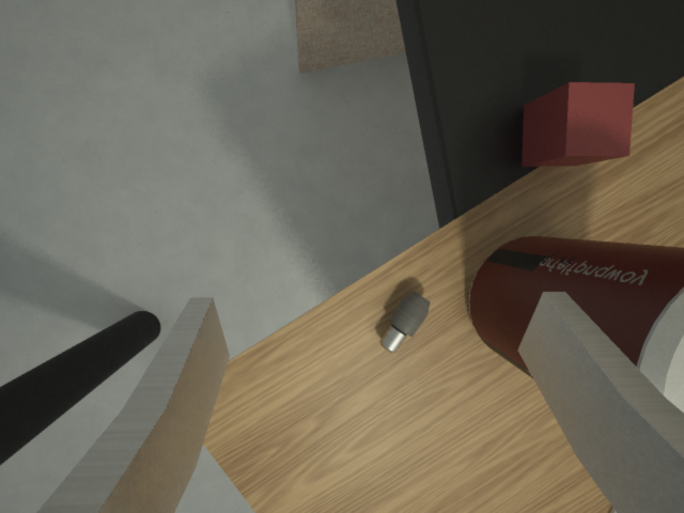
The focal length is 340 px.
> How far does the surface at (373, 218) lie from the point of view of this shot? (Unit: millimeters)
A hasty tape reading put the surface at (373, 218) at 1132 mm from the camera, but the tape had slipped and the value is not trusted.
Estimated at 939 mm.
